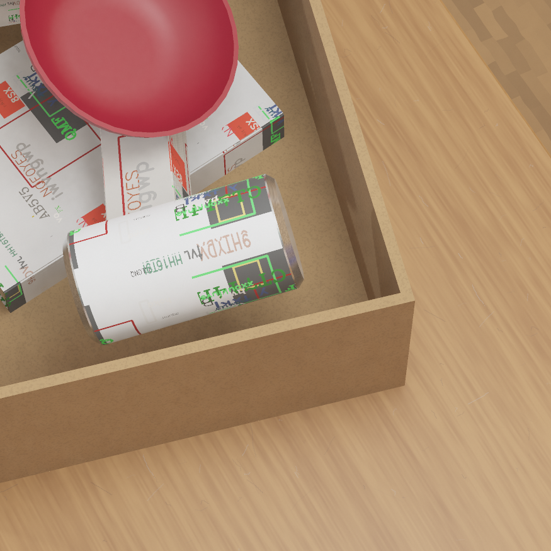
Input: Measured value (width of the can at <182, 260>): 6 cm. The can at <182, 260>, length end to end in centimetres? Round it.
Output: 11
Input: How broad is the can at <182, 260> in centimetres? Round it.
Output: 6
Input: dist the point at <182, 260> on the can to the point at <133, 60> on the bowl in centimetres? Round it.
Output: 16
